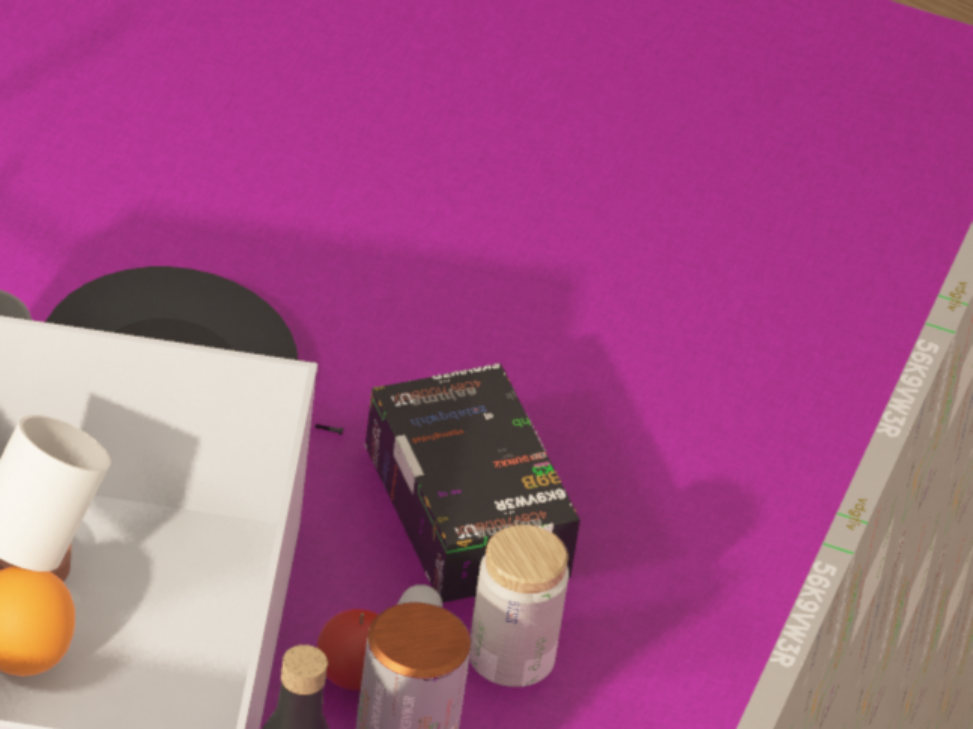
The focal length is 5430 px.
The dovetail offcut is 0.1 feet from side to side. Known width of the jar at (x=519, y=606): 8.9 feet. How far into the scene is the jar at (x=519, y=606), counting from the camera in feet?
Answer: 12.9 feet, roughly.
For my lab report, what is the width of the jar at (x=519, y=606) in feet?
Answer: That 8.9 feet doesn't fit this picture. I'd estimate 0.2 feet.
